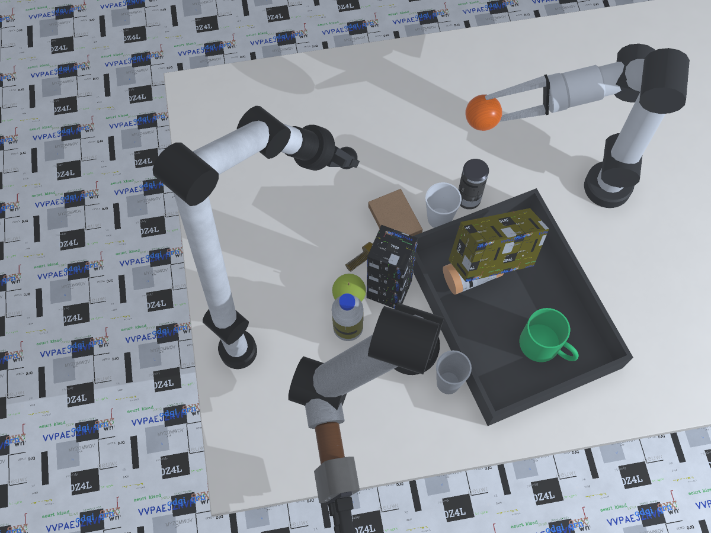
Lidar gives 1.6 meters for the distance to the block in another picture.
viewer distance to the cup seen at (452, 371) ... 1.69 meters
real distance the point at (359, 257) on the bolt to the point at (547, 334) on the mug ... 0.41 meters
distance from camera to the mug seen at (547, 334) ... 1.73 meters
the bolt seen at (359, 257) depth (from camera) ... 1.78 meters
